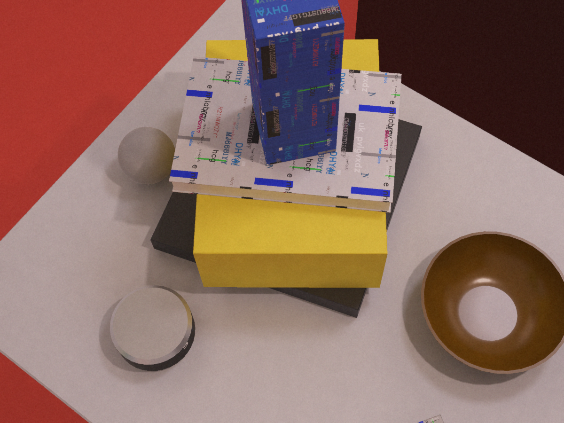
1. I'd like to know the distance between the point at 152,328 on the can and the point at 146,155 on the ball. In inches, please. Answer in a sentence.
A straight line from the point at 152,328 on the can to the point at 146,155 on the ball would be 7.5 inches long.
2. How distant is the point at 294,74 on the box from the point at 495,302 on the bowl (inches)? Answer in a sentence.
Taking depth into account, the point at 495,302 on the bowl and the point at 294,74 on the box are 14.4 inches apart.
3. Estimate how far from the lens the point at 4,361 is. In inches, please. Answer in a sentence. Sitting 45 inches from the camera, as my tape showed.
The distance between the lens and the point at 4,361 is 45 inches.
